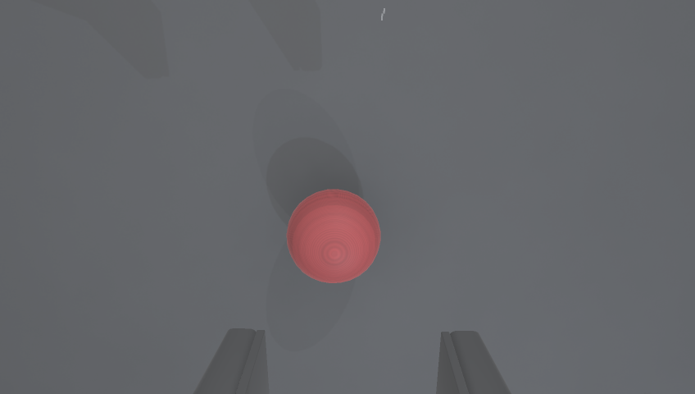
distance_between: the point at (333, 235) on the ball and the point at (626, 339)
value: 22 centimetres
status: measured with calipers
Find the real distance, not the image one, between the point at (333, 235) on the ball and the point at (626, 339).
22 centimetres.
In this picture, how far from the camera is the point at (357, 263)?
About 22.6 centimetres.
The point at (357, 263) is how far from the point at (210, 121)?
About 11.2 centimetres.
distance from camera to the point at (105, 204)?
About 25.9 centimetres.
